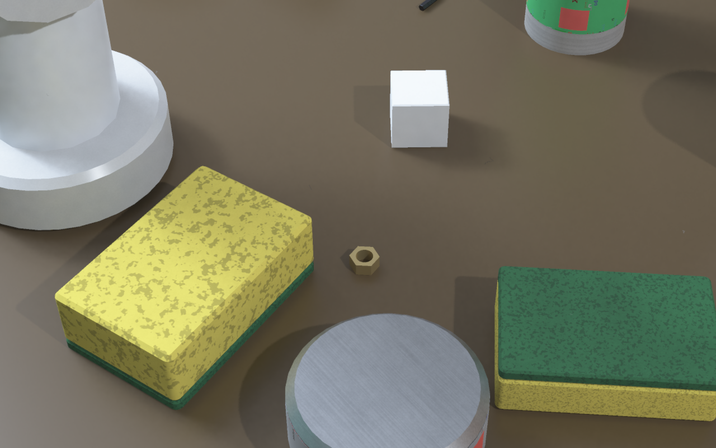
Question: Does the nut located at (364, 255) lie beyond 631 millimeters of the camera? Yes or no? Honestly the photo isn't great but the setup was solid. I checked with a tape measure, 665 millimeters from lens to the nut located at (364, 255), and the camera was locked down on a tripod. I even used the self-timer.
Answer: Yes

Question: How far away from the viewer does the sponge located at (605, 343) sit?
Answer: 586 millimeters

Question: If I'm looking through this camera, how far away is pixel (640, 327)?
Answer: 592 millimeters

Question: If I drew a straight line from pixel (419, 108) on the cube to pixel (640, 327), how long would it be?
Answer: 192 millimeters

